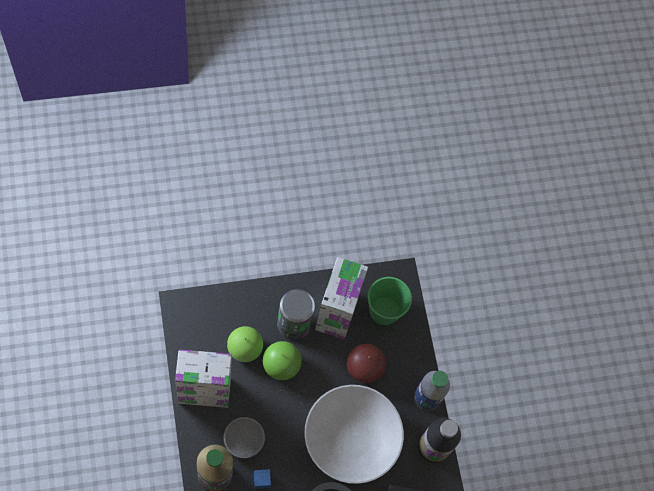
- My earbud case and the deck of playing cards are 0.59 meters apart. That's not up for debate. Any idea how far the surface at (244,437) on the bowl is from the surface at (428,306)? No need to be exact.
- Around 1 meter.
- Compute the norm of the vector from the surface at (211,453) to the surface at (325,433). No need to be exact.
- It comes to 0.3 meters.
